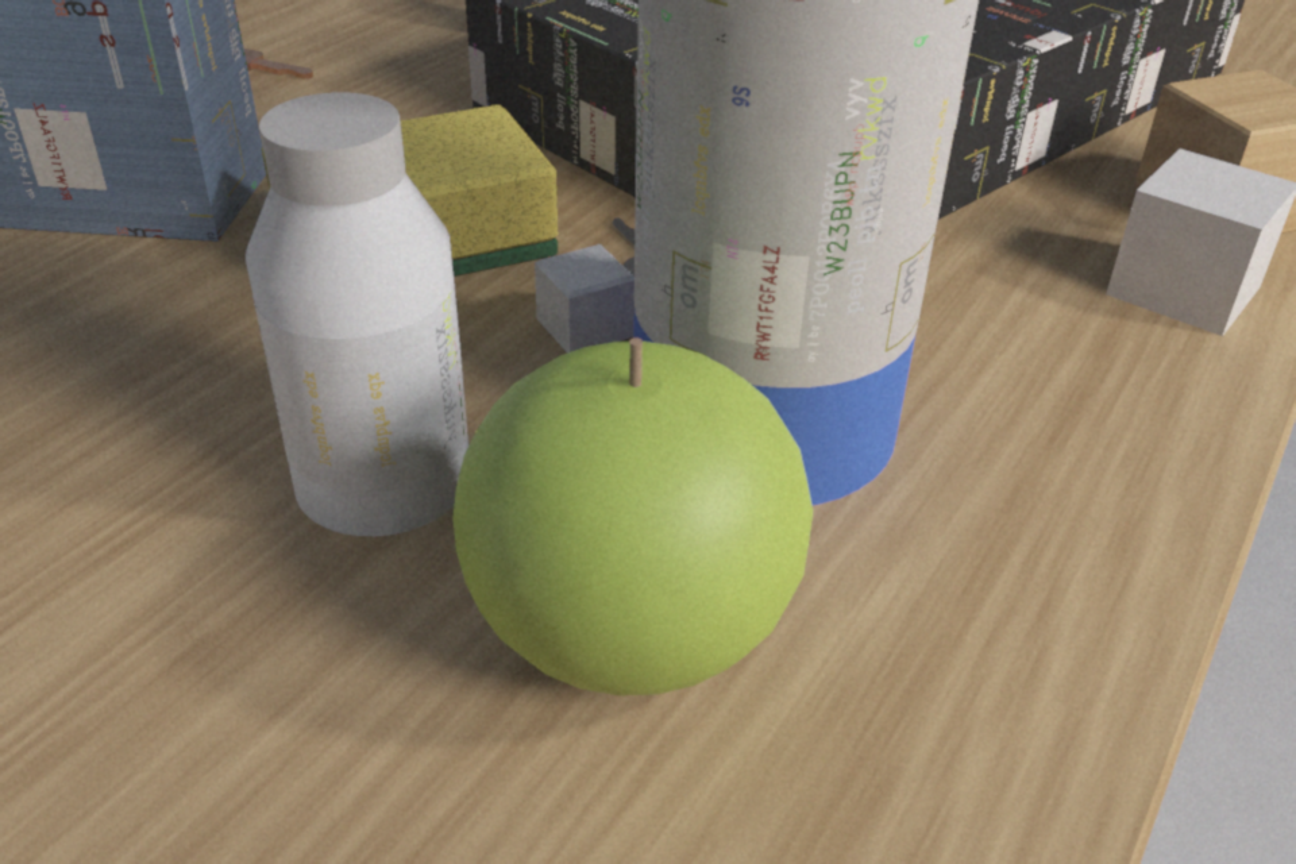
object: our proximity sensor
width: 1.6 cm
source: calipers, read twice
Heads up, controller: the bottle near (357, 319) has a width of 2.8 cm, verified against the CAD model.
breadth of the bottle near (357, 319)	2.8 cm
